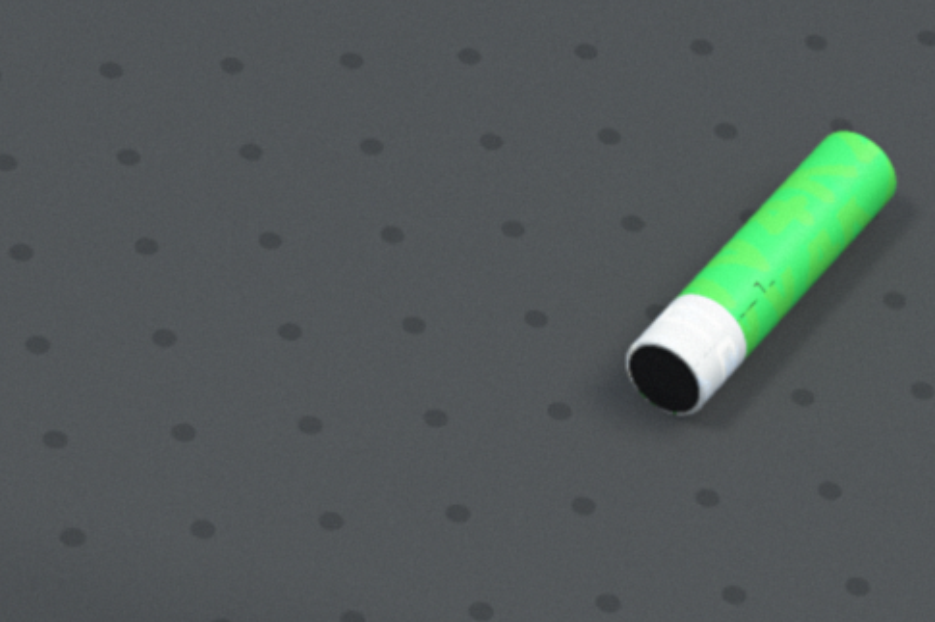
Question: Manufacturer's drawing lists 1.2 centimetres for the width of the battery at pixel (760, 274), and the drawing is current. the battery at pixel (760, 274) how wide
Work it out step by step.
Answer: Physical size ≈ 1.2 cm (your figure)
There's nothing to calculate: the width is 1.2 cm.
